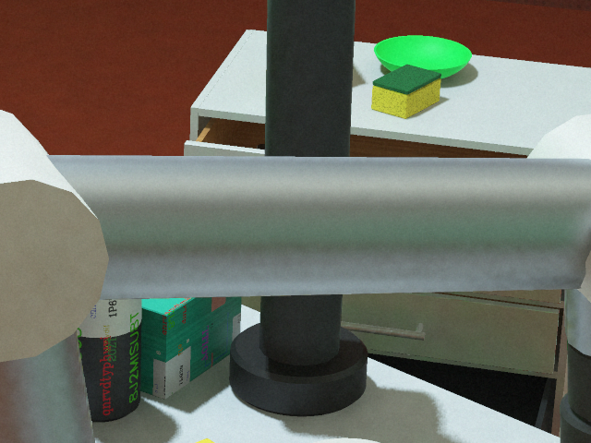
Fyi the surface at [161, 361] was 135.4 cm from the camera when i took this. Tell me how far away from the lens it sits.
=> 135.4 cm
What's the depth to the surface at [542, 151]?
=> 99.7 cm
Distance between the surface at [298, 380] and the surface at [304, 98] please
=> 17.5 cm
